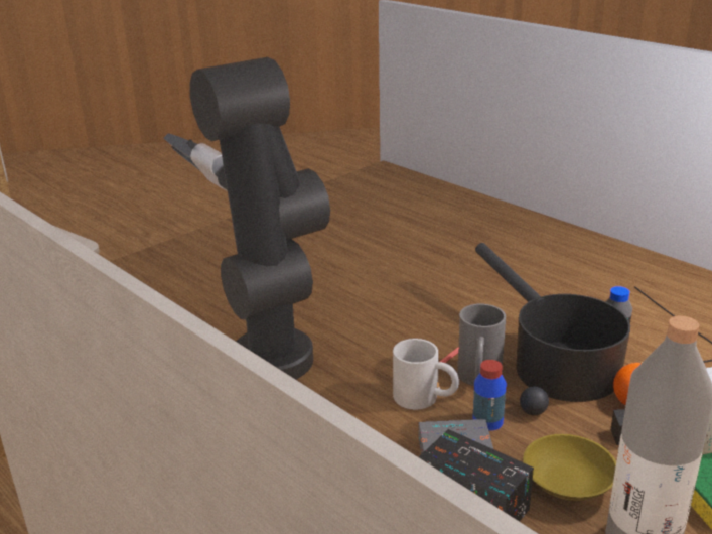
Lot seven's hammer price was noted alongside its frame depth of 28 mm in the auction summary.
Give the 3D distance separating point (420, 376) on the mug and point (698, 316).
572 mm
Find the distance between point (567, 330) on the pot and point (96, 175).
3095 mm
